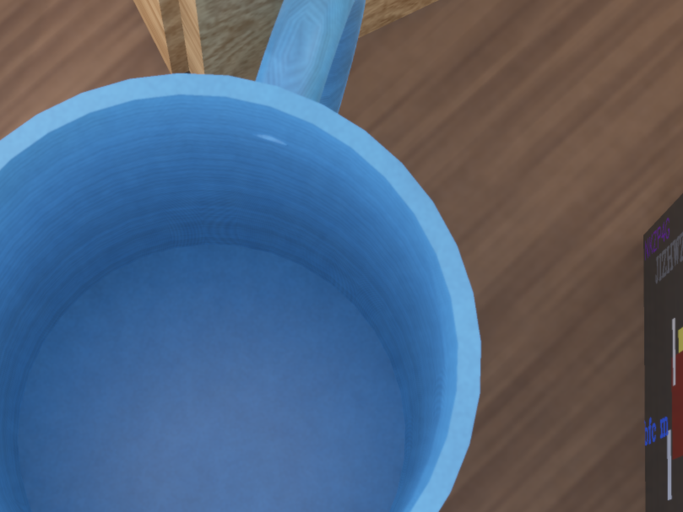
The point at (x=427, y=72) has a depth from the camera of 0.32m.
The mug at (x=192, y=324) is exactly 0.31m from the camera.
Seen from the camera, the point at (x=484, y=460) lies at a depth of 0.31m.
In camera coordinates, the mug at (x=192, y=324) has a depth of 0.31m.
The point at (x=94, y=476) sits 0.3m from the camera.
